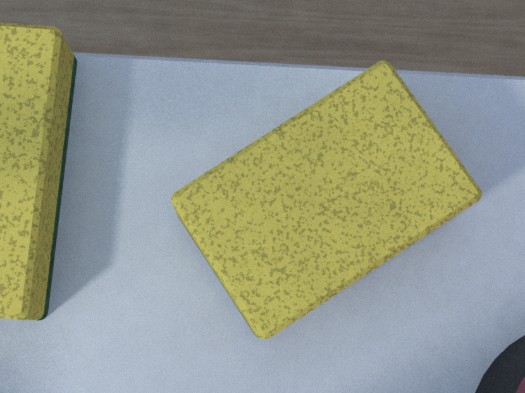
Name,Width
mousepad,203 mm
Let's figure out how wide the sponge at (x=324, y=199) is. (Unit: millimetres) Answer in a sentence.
The width of the sponge at (x=324, y=199) is 59 mm.

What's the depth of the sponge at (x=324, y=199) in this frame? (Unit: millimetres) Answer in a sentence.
Measured from the camera, the sponge at (x=324, y=199) is 280 mm away.

